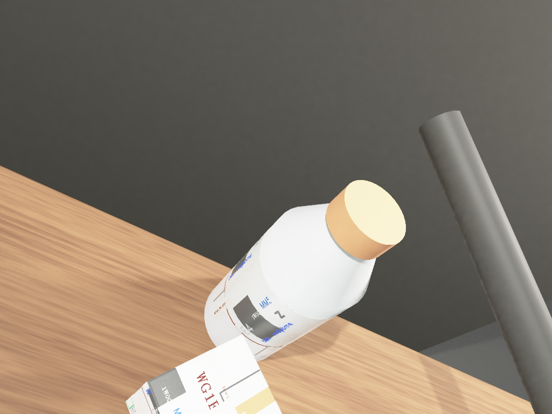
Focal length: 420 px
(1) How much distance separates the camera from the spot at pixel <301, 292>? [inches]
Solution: 6.9
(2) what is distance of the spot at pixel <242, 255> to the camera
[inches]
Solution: 32.1
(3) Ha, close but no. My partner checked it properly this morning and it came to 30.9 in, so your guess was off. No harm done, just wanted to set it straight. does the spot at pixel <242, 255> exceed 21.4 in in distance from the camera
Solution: Yep
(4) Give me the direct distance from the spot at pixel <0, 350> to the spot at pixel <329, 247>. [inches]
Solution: 5.9
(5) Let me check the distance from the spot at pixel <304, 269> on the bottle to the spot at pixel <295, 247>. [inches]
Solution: 0.4
